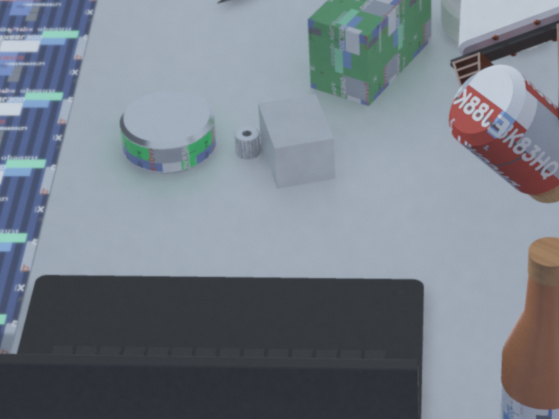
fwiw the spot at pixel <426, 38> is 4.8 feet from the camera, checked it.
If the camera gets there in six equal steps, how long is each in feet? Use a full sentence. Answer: That would be 0.8 feet.
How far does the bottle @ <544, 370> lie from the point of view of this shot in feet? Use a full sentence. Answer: In camera coordinates, the bottle @ <544, 370> has a depth of 3.4 feet.
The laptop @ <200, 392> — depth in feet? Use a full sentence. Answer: Relative to the camera, the laptop @ <200, 392> sits at a depth of 3.4 feet.
